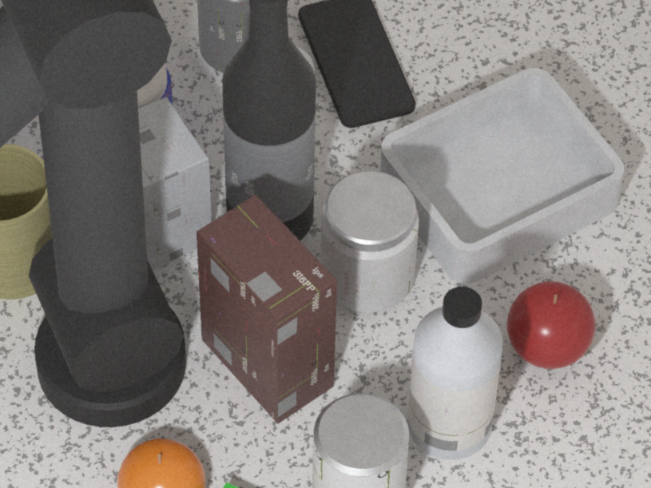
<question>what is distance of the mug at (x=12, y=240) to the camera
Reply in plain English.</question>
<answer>That's 2.02 m.</answer>
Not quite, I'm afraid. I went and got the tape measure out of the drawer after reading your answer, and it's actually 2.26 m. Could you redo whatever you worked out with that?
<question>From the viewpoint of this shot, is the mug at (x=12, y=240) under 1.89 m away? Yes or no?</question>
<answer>no</answer>
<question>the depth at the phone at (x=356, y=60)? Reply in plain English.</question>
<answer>2.5 m.</answer>
